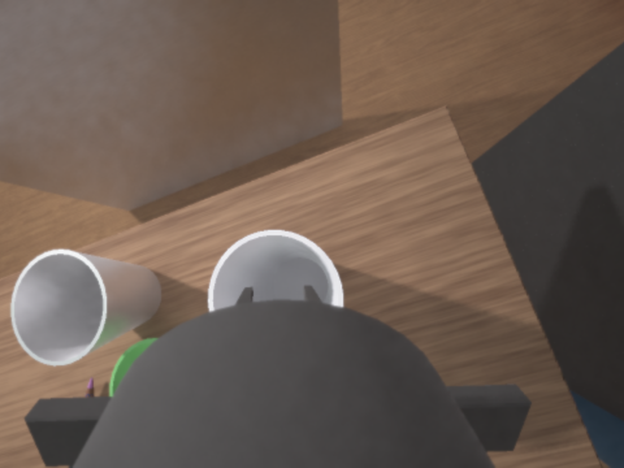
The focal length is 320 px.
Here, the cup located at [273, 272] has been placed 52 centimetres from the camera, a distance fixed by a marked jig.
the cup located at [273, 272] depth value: 52 centimetres
